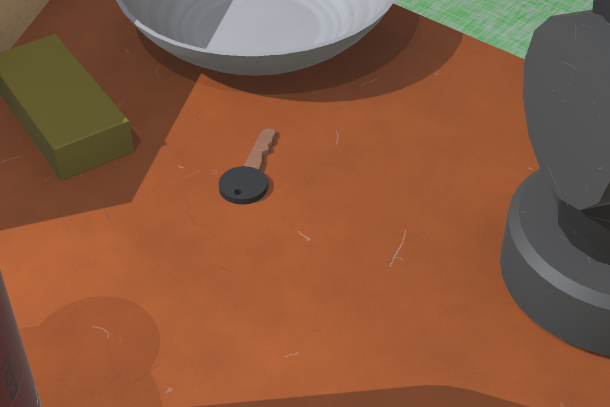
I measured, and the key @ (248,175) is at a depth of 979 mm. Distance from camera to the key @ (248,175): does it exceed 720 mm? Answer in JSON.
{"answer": true}
